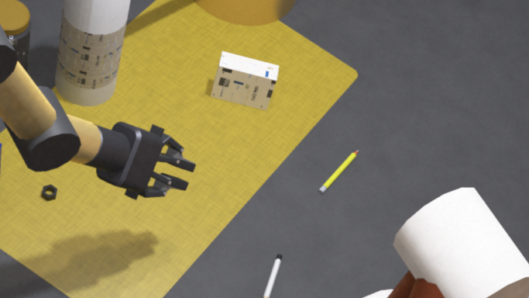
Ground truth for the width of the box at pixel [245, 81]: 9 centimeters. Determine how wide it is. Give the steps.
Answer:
Actual size ~ 9.0 cm (as stated)
There's nothing to calculate: the width is 9.0 cm.
